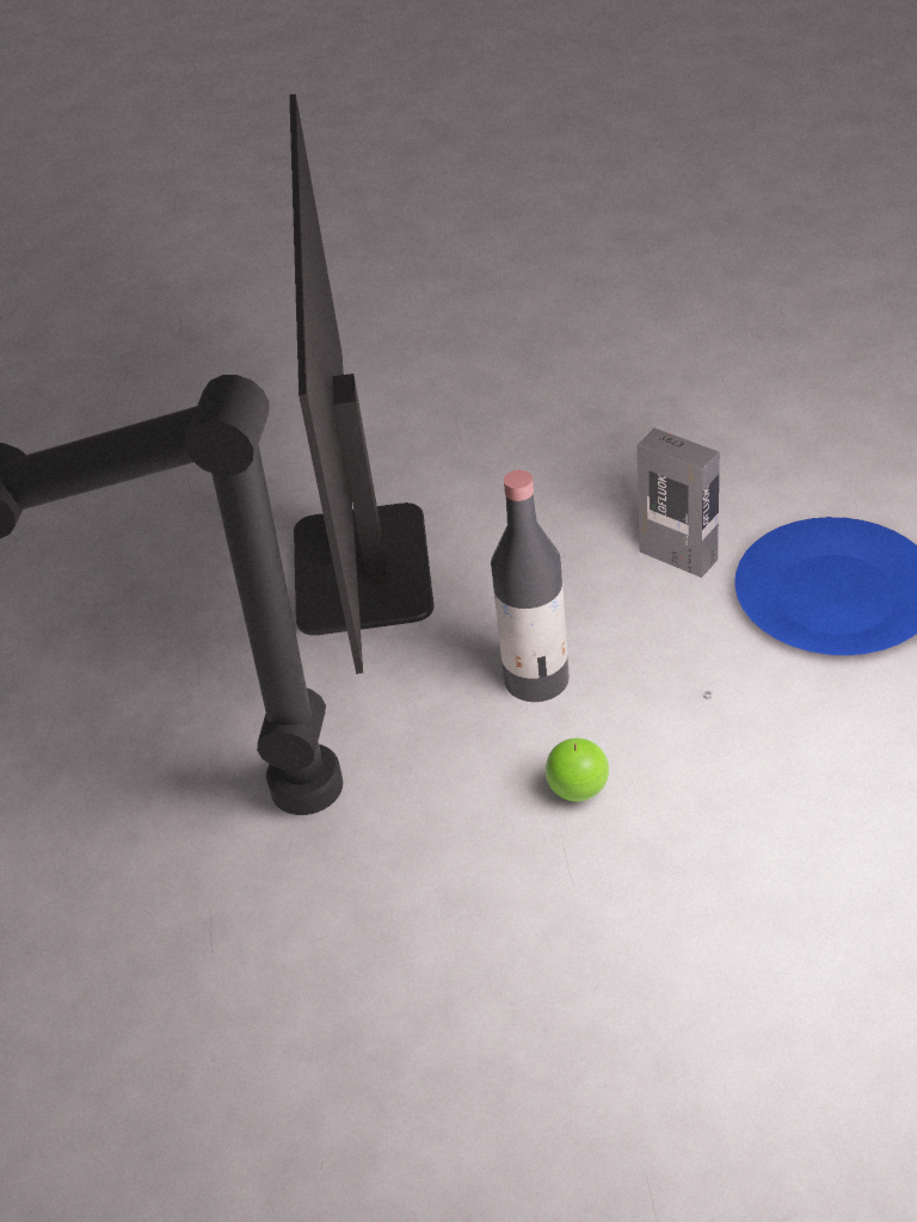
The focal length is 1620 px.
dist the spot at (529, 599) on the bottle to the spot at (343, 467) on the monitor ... 0.29 meters
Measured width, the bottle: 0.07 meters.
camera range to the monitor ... 1.78 meters
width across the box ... 0.09 meters
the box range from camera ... 1.82 meters
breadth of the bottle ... 0.07 meters
